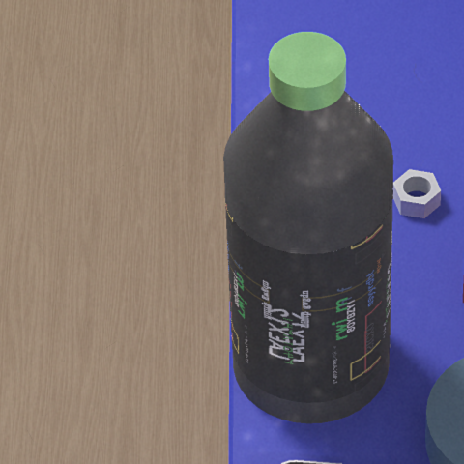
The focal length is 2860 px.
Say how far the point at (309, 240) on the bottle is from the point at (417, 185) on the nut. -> Approximately 18.4 cm.
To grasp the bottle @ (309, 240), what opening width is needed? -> About 6.7 cm.
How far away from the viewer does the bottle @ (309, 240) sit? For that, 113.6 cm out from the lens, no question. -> It's 113.6 cm.
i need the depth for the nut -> The camera is 131.2 cm from the nut.
